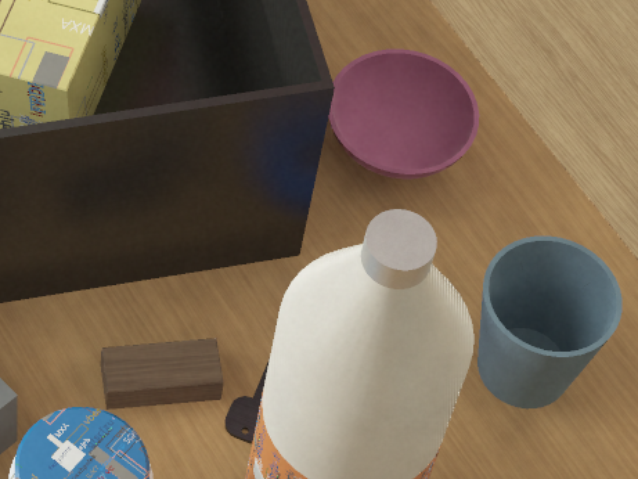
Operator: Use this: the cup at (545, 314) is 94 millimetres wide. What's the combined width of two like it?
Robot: 188 millimetres
